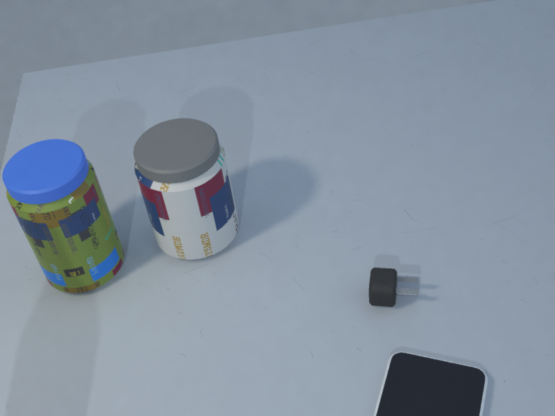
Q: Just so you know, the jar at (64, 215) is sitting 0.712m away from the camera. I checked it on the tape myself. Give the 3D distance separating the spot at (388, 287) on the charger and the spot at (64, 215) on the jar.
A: 0.315m
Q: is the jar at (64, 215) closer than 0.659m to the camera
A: no
